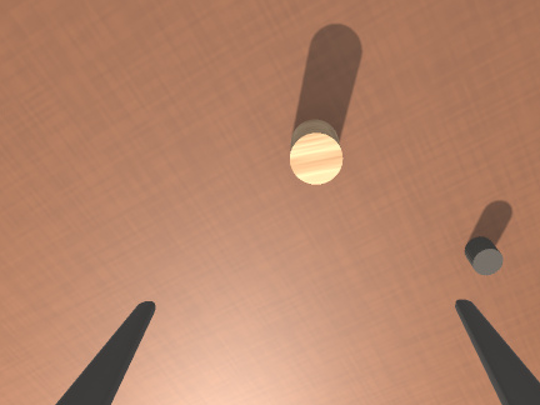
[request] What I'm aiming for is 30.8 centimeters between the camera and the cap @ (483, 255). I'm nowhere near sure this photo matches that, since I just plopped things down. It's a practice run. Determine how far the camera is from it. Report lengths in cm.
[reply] 27.2 centimeters.
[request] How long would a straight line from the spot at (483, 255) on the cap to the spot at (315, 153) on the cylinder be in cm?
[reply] 11.6 centimeters.
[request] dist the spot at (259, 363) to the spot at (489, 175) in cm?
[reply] 18.7 centimeters.
